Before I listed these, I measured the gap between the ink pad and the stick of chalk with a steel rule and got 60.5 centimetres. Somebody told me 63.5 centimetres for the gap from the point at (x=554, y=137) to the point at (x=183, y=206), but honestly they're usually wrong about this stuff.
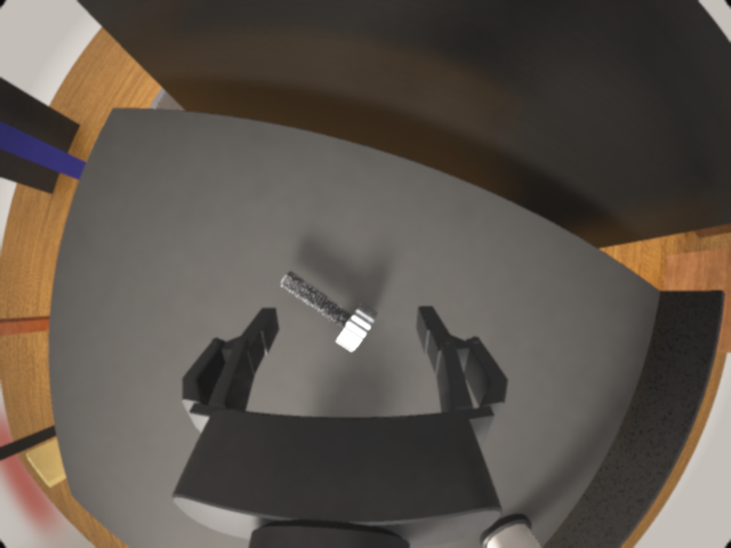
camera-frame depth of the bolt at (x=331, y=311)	27.5 centimetres
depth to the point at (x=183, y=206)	31.3 centimetres
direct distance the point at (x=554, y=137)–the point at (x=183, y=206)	51 centimetres
